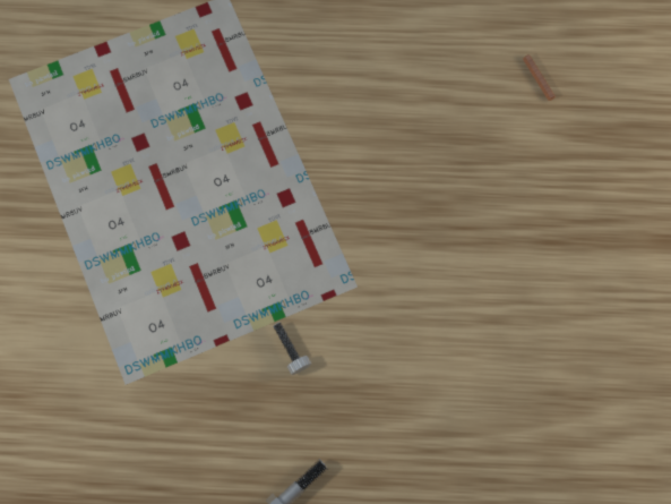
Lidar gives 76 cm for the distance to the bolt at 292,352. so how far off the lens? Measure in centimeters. 76
